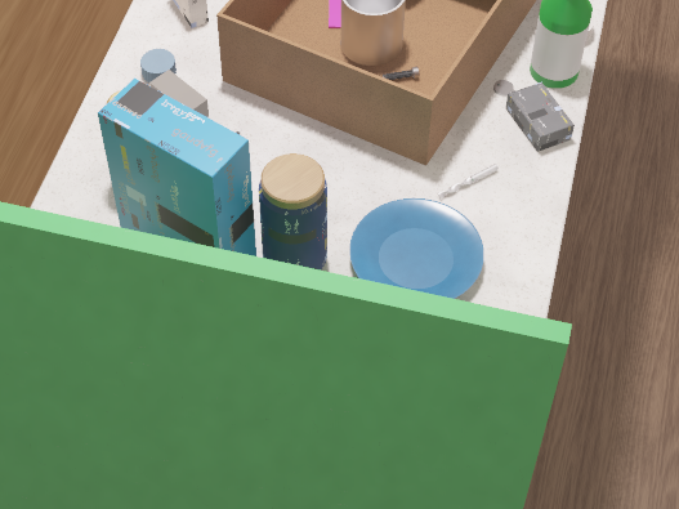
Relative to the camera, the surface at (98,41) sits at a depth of 240.4 centimeters.
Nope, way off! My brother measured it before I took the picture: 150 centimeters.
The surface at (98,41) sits 150 centimeters from the camera.
